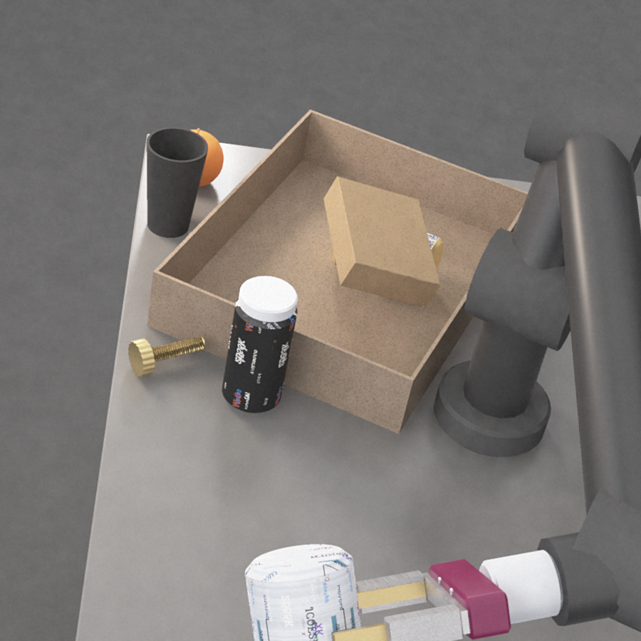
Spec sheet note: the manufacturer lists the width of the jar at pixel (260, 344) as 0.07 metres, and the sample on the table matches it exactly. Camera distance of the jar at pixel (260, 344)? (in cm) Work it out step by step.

Physical size = 7.0 cm (your figure)
Edges: (230, 339), (289, 349)
Size in pixels = √((289 - 230)² + (349 - 339)²) = 60 px
Focal length ≈ 1530 px
Depth = focal length × physical size / size in pixels = 1530 × 7.0 / 60 = 178.5 cm
